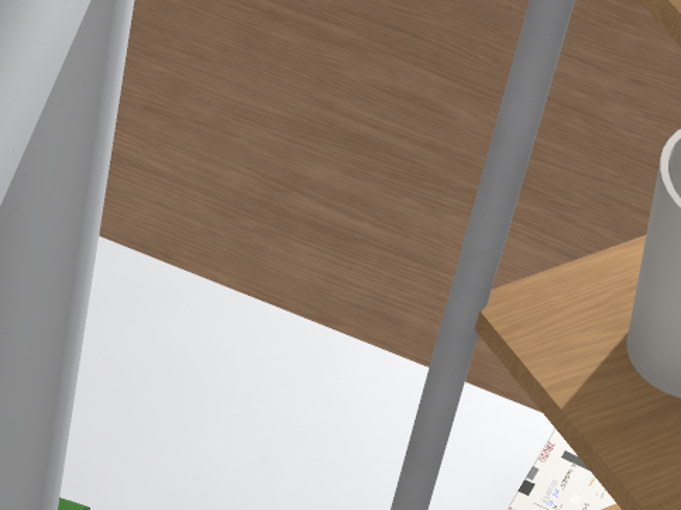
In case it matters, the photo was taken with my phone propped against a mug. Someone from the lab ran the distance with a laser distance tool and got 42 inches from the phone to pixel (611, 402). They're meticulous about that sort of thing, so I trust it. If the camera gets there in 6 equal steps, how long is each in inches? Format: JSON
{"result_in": 7}
